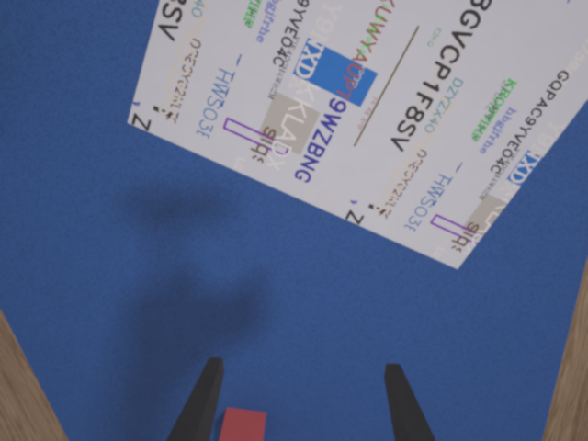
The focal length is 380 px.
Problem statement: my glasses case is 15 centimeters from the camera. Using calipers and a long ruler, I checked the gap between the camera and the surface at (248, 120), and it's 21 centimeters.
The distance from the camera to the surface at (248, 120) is 21 centimeters.
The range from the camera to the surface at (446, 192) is 22 centimeters.
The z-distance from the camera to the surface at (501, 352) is 27 centimeters.
